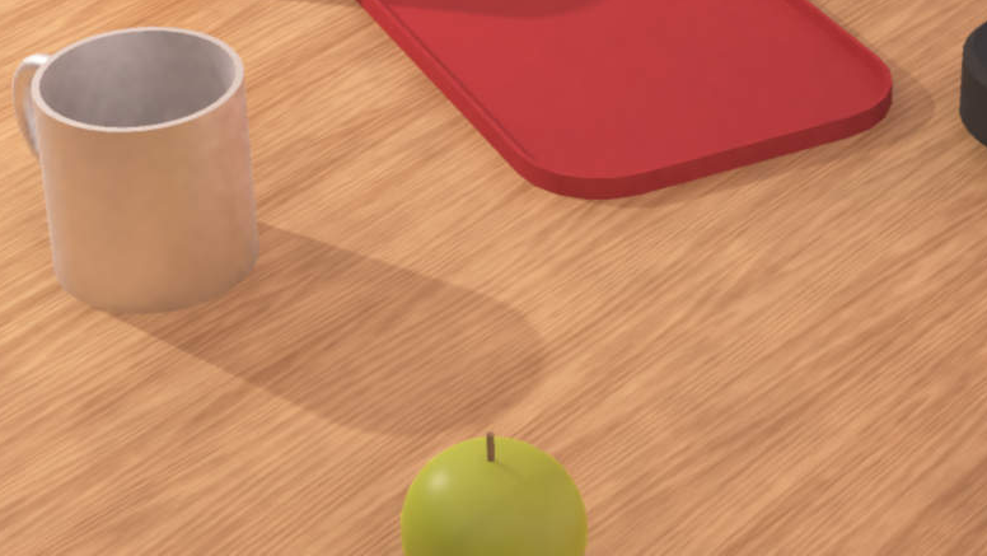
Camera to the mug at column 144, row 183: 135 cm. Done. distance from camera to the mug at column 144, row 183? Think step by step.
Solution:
Depth ≈ 135.0 cm (your figure)
Answer: 135.0 cm
